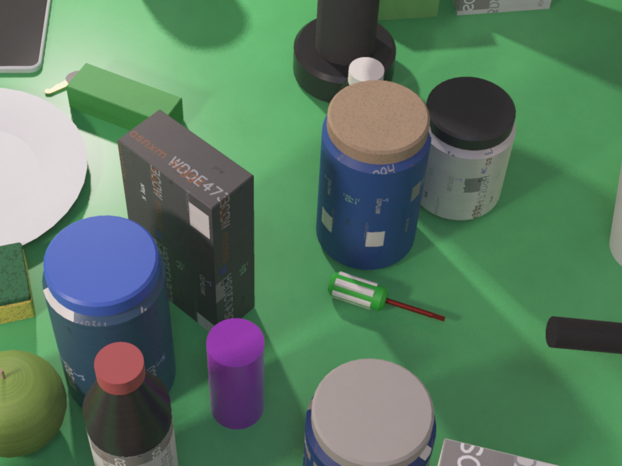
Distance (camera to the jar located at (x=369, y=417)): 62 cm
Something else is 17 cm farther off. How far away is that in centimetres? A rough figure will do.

Going by the figure you gave, it's 79 cm.

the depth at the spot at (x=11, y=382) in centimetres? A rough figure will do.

It's 65 cm away.

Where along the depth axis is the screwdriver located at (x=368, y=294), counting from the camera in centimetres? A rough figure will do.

74 cm.

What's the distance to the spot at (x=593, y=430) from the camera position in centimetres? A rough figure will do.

It's 71 cm away.

